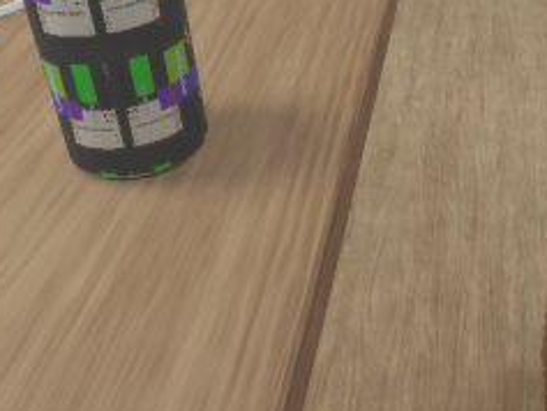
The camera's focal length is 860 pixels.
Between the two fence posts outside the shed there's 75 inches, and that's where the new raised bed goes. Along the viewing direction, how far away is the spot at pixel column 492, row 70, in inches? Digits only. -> 71.6
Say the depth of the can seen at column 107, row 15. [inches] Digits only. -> 13.4
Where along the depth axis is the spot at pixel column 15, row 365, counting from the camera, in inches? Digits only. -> 11.7
